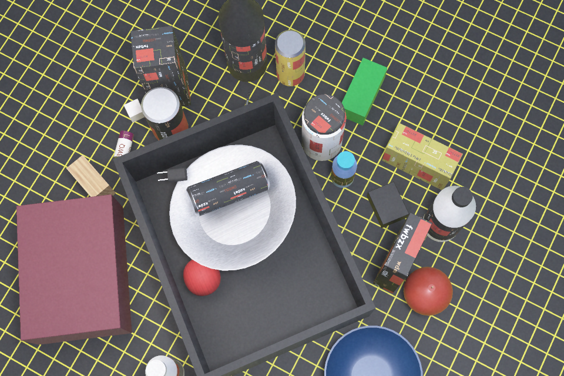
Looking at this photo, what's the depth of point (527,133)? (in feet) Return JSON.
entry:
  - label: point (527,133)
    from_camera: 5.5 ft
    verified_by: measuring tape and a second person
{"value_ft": 5.5}
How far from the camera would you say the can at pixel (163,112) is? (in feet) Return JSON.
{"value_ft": 5.1}
